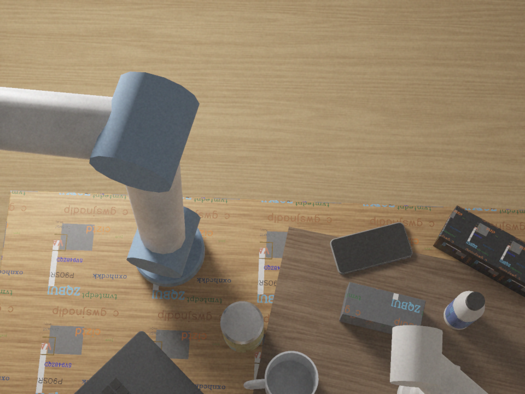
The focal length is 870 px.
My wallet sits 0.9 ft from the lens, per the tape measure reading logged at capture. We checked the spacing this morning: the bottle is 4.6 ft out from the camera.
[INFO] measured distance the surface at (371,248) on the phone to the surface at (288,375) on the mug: 0.9 ft
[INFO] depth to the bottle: 4.6 ft
